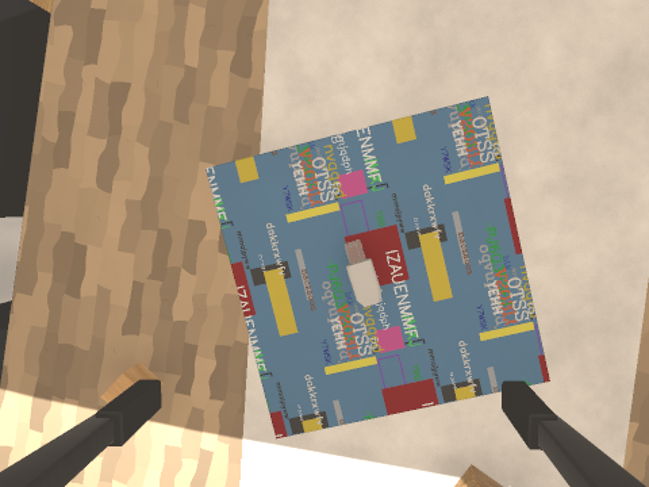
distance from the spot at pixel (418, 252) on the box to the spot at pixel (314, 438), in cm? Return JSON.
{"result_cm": 22}
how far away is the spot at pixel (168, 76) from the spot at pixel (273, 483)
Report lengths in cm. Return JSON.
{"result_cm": 38}
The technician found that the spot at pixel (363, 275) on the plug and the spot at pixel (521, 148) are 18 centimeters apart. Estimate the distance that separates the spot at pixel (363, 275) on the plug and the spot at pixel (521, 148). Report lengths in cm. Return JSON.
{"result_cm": 18}
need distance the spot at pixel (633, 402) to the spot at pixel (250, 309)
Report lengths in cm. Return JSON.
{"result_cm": 33}
